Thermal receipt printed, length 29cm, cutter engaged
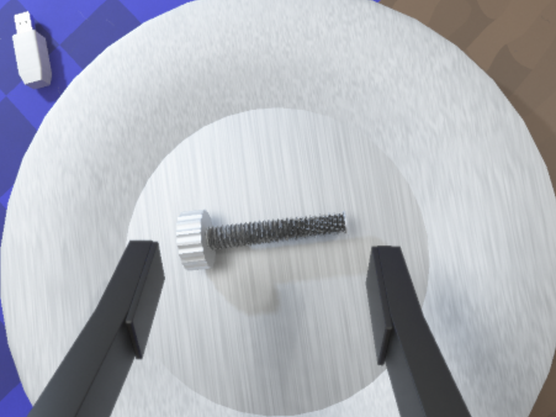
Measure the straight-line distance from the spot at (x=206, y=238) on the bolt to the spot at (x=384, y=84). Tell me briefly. It comes to 12cm.
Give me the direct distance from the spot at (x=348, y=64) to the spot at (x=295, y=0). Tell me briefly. About 4cm, straight-line.
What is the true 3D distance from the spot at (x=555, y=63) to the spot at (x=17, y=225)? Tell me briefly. I'd say 28cm.
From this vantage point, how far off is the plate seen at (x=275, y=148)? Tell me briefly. About 26cm from the camera.
